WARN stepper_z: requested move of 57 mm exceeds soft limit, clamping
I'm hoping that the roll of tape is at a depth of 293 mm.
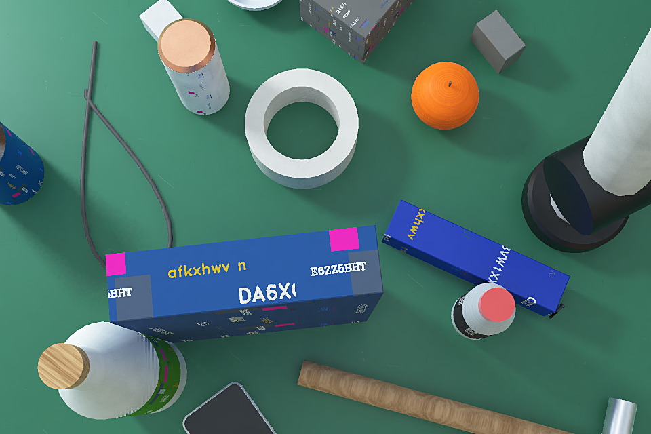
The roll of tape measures 112 mm across.
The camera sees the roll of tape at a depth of 904 mm.
